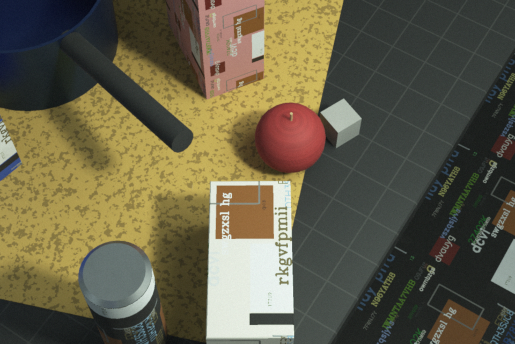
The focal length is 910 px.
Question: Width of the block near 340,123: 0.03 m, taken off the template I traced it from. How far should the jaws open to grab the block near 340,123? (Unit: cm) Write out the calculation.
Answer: True size = 3.0 cm (your figure)
No estimate is needed, so the answer is 3.0 cm.
